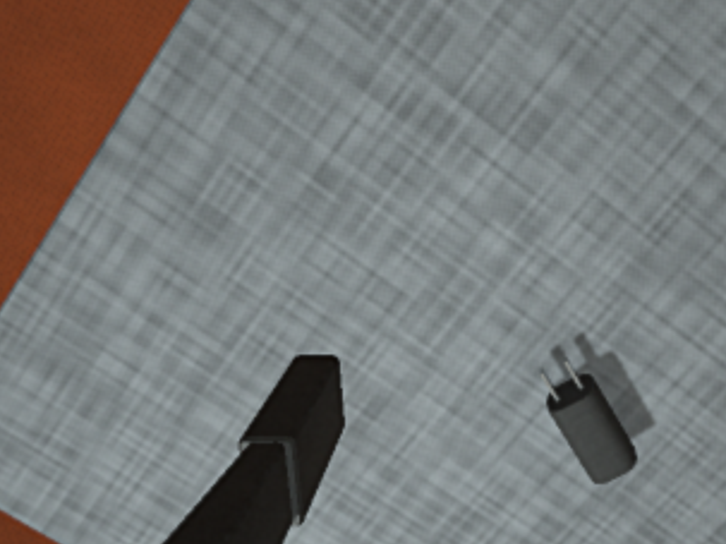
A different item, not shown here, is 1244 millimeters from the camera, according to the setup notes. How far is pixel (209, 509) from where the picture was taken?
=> 94 millimeters
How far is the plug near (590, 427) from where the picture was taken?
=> 327 millimeters
